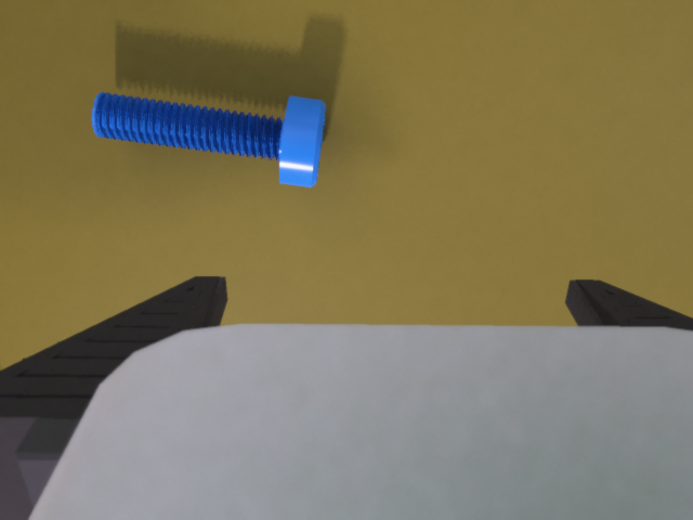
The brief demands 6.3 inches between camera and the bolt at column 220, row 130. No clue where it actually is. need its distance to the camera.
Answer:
about 5.2 inches
